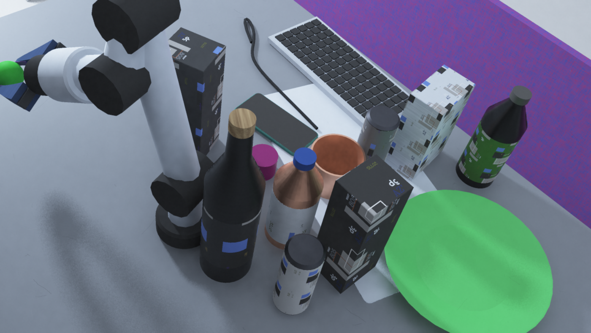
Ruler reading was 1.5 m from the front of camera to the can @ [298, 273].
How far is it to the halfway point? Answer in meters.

0.75 m.

